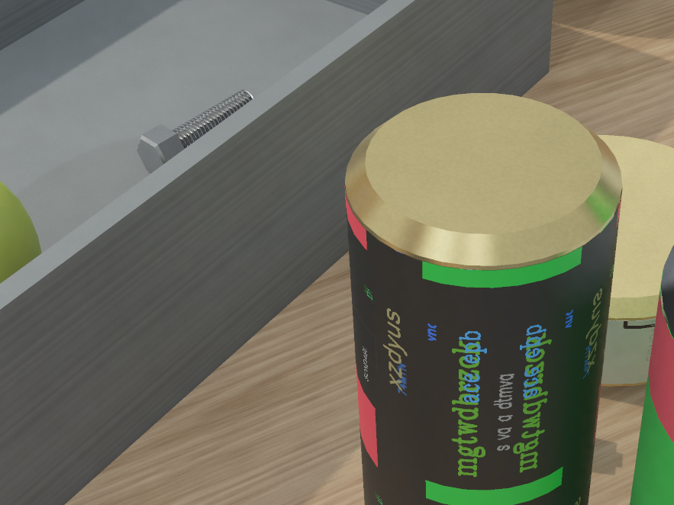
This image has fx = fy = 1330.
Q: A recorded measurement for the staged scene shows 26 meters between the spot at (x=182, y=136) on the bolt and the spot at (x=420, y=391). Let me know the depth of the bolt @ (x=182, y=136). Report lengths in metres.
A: Roughly 0.471 meters.
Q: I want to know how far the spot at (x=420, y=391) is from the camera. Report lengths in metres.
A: About 0.262 meters.
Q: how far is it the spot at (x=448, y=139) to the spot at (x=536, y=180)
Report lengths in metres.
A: It comes to 0.021 meters.
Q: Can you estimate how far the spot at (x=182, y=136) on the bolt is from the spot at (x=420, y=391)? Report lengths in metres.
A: That 26 meters doesn't fit this picture. I'd estimate 0.232 meters.
